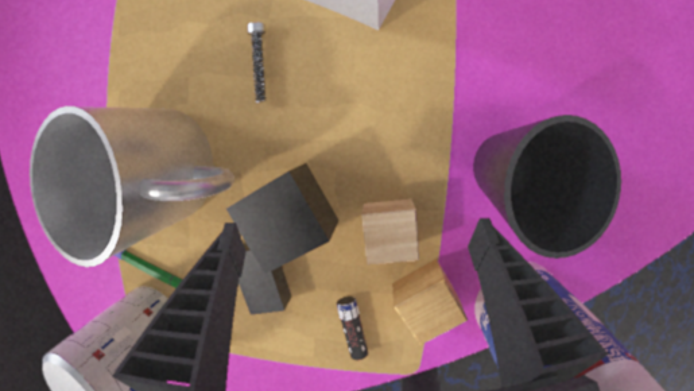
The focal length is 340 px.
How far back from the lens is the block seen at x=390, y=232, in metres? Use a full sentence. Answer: The z-distance from the camera to the block seen at x=390, y=232 is 0.193 meters.
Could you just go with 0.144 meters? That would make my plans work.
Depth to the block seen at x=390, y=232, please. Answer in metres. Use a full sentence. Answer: The distance between the lens and the block seen at x=390, y=232 is 0.193 meters.
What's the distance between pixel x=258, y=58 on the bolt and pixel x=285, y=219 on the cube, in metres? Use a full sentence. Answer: The vector from pixel x=258, y=58 on the bolt to pixel x=285, y=219 on the cube has a length of 0.107 meters.
